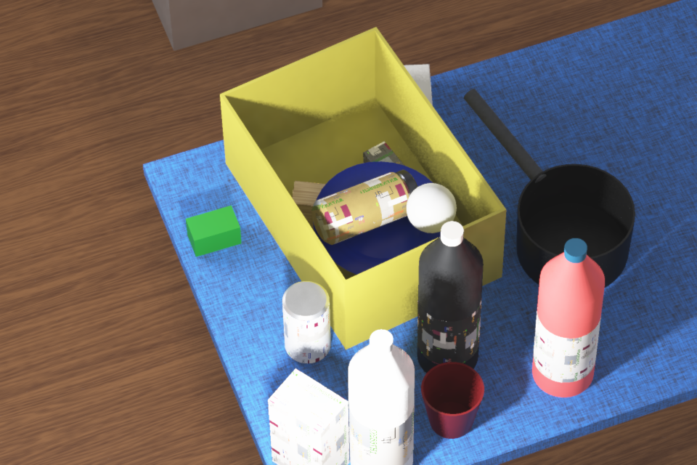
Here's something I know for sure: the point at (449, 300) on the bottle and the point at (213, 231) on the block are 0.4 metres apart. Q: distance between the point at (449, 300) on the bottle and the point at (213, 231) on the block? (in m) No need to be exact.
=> 0.4 metres
